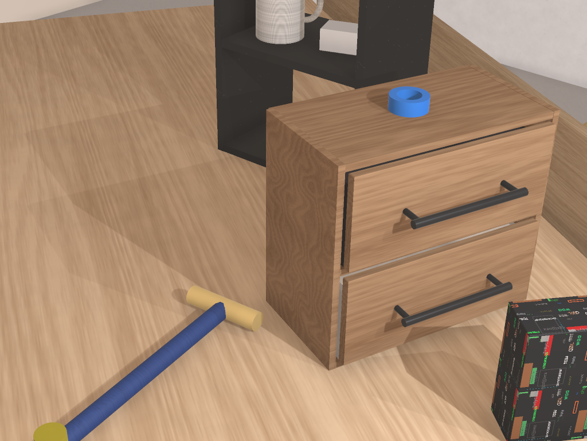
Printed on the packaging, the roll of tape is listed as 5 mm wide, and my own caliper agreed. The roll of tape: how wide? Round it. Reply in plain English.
About 5 cm, going by the photo. Is 5 mm a typo?
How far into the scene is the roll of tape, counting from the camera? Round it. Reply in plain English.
I'd estimate 114 cm.
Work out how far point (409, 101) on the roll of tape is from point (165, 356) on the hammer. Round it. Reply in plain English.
Just about 43 cm.
